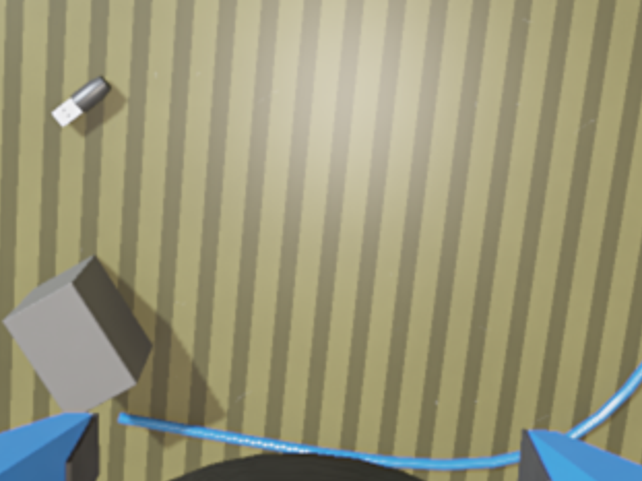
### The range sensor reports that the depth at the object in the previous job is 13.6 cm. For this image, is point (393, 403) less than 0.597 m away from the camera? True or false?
True.

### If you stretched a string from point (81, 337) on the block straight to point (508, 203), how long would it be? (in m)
About 0.221 m.

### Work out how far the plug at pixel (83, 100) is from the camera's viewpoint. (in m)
About 0.401 m.

